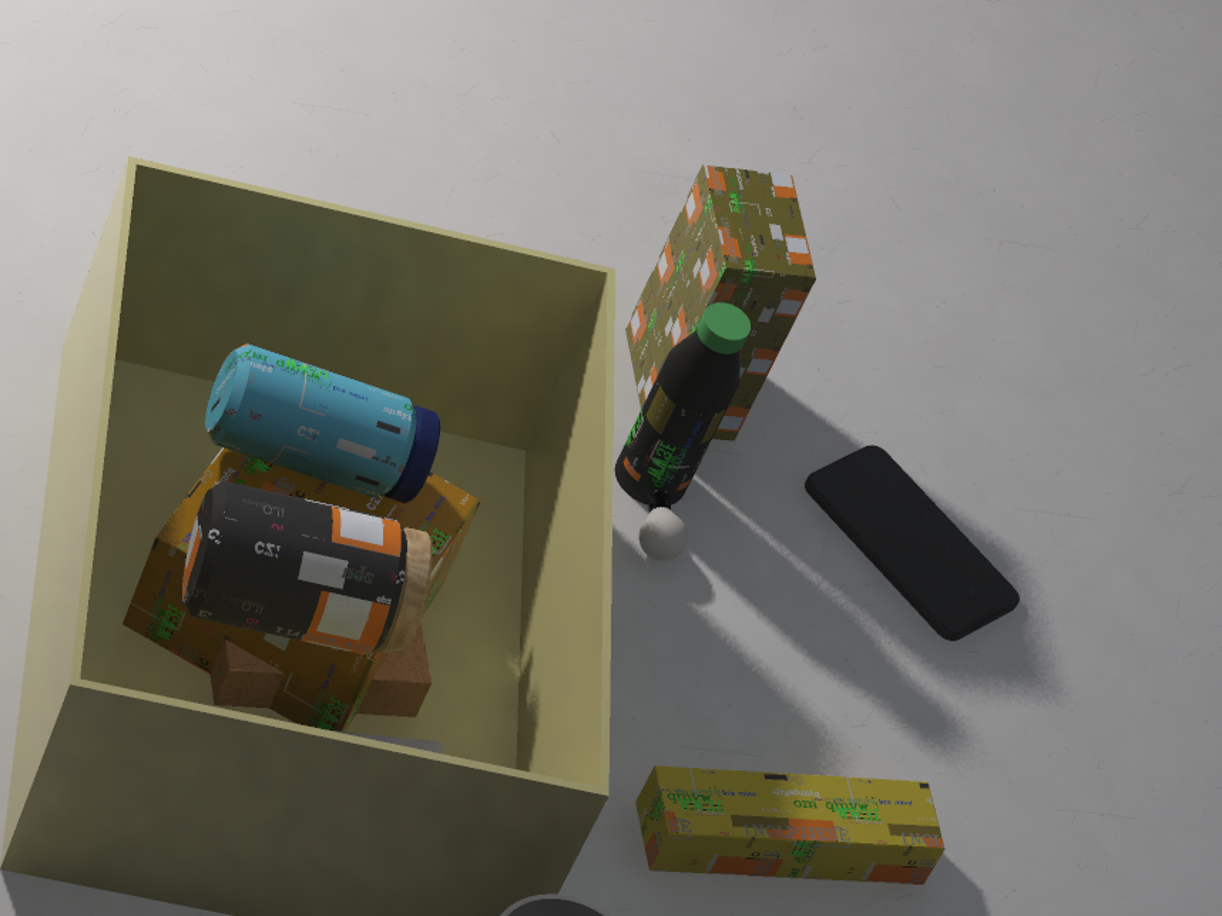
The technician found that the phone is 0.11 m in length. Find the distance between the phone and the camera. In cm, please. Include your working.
Physical span = 11.0 cm, as given
Endpoints: (837, 461), (987, 623)
Apparent span = sqrt((987 - 837)^2 + (623 - 461)^2) = 221 px
Focal length ≈ 4850 px
Distance = focal length * physical span / apparent span = 4850 * 11.0 / 221 = 241.4 cm
